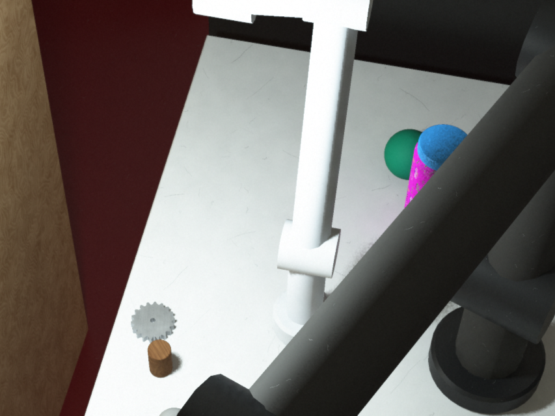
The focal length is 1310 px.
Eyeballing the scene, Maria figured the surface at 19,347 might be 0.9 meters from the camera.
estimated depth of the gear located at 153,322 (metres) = 1.6
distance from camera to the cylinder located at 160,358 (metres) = 1.5
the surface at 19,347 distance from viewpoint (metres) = 2.2
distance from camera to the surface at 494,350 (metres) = 1.5
